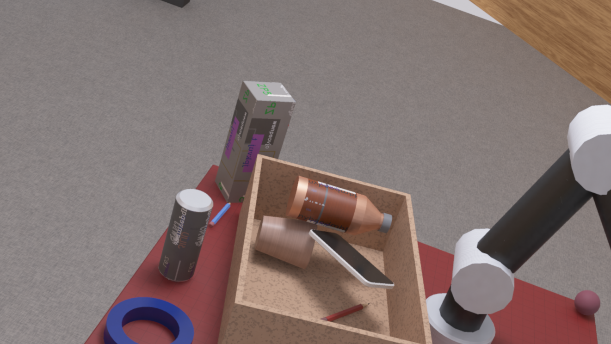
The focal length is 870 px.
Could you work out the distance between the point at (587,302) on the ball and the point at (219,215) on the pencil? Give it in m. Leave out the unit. 0.64
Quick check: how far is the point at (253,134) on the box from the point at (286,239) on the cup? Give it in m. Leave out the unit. 0.19
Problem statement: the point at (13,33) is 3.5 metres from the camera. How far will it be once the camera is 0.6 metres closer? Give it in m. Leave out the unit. 2.9
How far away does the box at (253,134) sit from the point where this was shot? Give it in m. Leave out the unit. 1.42
